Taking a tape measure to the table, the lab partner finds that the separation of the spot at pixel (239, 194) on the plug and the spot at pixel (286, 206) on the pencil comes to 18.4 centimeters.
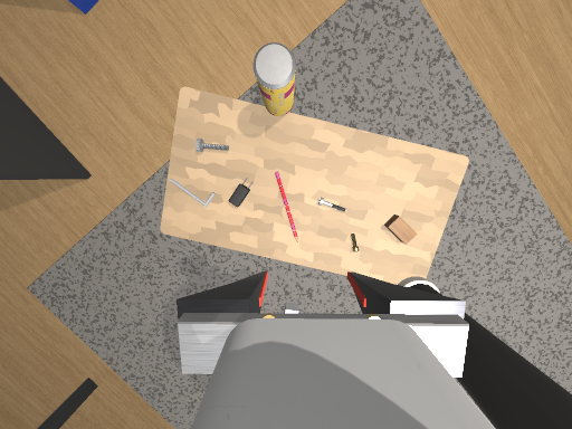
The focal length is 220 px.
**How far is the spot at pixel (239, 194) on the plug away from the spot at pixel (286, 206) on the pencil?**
18.4 centimeters

